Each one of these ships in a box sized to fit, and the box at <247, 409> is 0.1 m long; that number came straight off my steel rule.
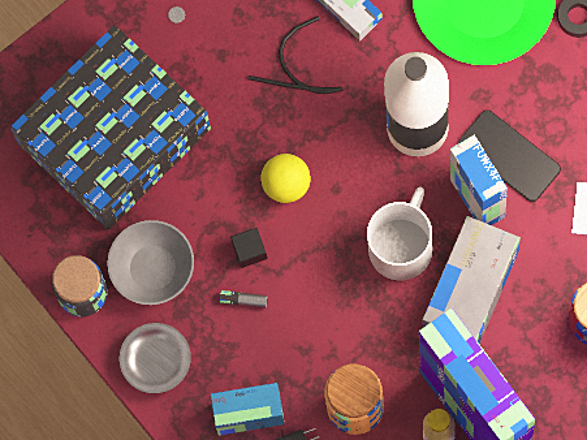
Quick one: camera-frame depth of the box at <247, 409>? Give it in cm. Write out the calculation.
Physical span ≈ 10.0 cm, as given
Edges: (213, 414), (280, 403)
Span in pixels = √((280 − 213)² + (414 − 403)²) = 68 px
Focal length ≈ 3570 px
Depth = focal length × physical span ÷ span in pixels = 3570 × 10.0 ÷ 68 = 525.0 cm
